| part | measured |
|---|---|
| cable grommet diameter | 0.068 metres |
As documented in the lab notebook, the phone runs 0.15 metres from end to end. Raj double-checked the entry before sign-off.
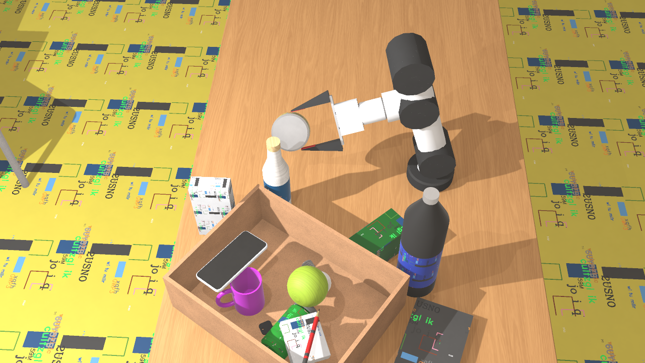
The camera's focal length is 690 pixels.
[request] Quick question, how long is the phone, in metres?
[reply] 0.15 m
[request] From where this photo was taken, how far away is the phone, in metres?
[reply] Around 1.45 m
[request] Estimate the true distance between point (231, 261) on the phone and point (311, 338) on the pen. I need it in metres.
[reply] Around 0.24 m
